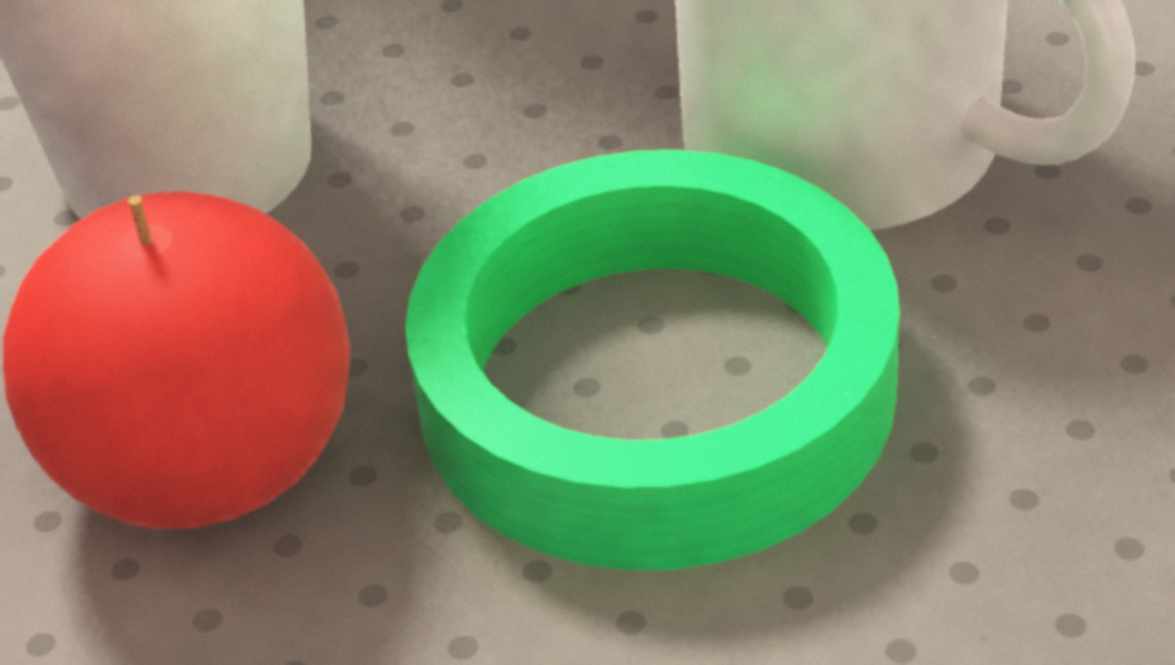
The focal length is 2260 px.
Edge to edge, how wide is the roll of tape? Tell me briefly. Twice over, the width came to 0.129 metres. 0.129 metres
